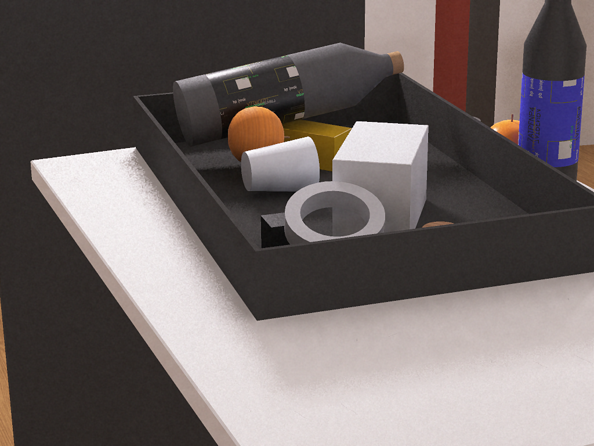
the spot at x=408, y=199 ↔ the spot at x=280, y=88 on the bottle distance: 1 foot.
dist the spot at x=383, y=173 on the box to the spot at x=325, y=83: 1 foot.
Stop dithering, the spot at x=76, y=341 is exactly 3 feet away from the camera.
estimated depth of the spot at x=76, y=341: 3 feet.
